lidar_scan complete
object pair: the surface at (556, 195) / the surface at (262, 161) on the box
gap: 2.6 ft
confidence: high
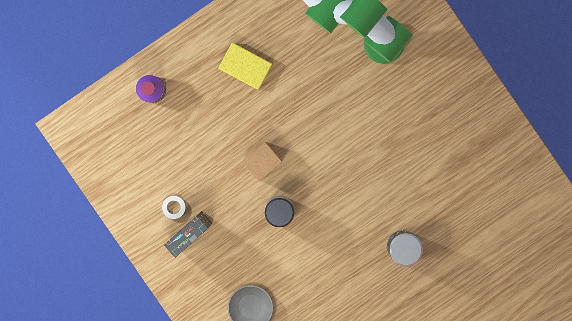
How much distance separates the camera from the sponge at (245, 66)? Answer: Approximately 13.6 ft
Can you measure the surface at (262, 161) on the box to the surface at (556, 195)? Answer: 2.6 ft
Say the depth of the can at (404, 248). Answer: Approximately 13.3 ft
